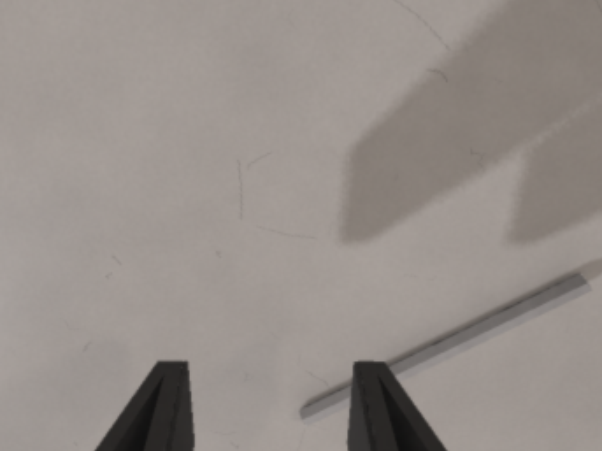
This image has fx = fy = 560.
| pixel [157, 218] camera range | 10.4 cm. |
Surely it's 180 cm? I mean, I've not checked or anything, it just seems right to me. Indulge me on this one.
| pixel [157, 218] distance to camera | 10.4 cm. |
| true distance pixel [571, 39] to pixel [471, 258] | 4.2 cm. |
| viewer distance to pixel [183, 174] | 10.1 cm. |
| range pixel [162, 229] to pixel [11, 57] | 4 cm. |
